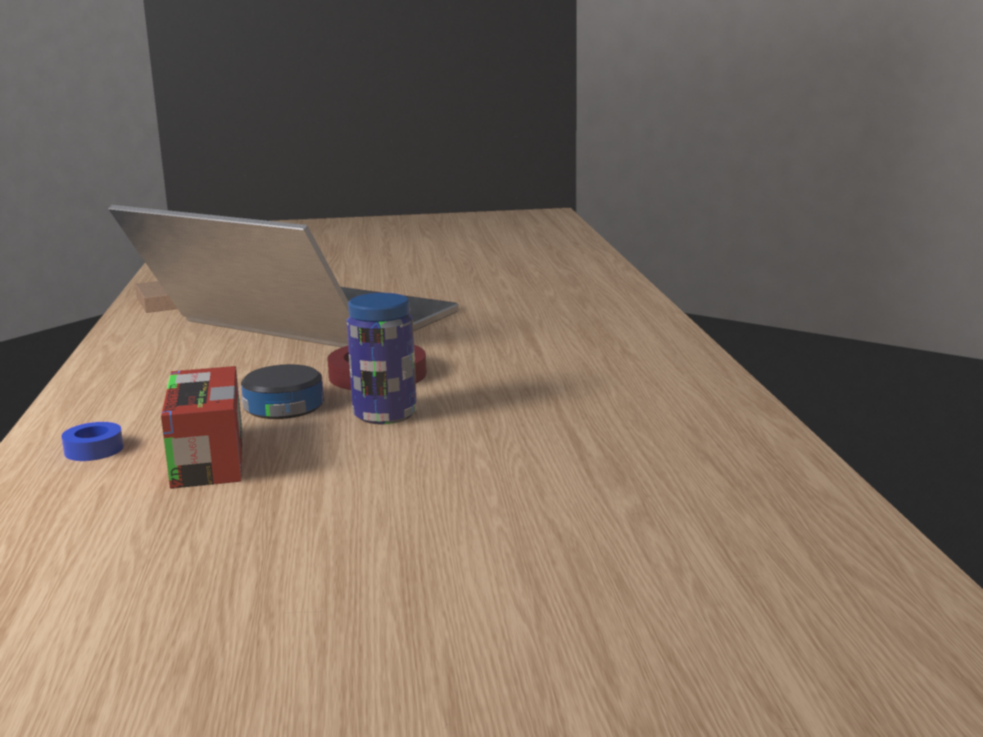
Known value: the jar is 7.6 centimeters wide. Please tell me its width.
No need to estimate: it's 7.6 centimeters.
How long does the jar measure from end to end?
It's 15.4 centimeters long.
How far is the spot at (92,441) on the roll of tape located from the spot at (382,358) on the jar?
I get 33.4 centimeters.
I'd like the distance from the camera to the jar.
It's 127.8 centimeters away.
